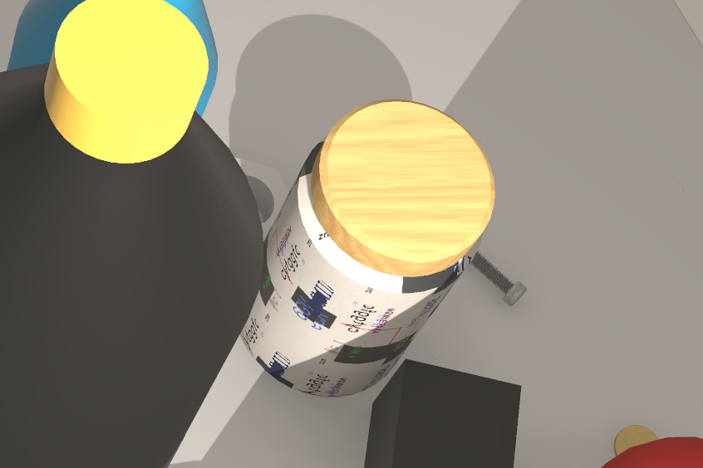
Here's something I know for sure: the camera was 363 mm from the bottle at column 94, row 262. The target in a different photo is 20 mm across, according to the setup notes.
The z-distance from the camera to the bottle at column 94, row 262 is 363 mm.
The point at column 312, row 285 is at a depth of 561 mm.
